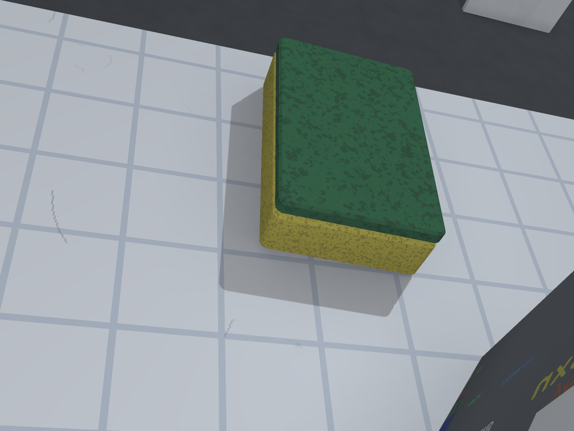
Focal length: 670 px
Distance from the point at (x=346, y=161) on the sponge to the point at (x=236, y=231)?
As the crow flies, the point at (x=346, y=161) on the sponge to the point at (x=236, y=231) is 46 mm.
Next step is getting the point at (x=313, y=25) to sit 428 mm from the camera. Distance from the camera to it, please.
Relative to the camera, the point at (x=313, y=25) sits at a depth of 1514 mm.
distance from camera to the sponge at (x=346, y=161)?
In camera coordinates, the sponge at (x=346, y=161) has a depth of 235 mm.
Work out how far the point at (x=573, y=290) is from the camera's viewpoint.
Relative to the camera, the point at (x=573, y=290) sits at a depth of 175 mm.
